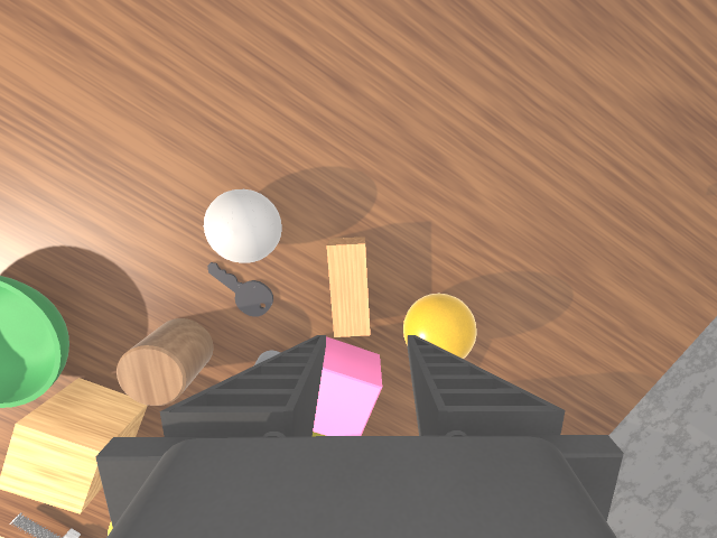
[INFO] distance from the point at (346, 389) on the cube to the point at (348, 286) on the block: 5.7 cm.
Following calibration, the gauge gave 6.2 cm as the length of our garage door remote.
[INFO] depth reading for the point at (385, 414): 25.9 cm.
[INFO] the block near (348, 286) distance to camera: 21.3 cm.
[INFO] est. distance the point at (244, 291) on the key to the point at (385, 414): 12.6 cm.
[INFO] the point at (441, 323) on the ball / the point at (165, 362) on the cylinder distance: 14.9 cm.
